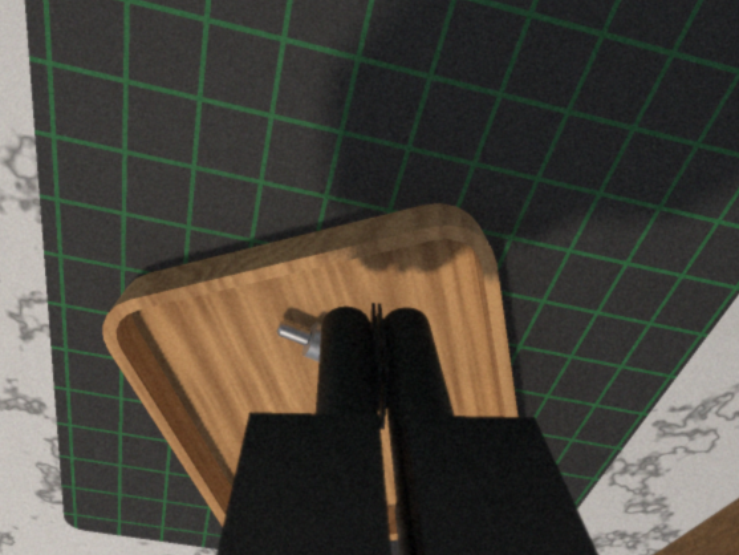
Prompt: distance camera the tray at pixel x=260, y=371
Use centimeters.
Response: Around 17.8 cm

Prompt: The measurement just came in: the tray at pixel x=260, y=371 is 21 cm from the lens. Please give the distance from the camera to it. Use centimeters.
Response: 21 cm

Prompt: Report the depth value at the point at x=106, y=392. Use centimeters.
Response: Around 21.8 cm

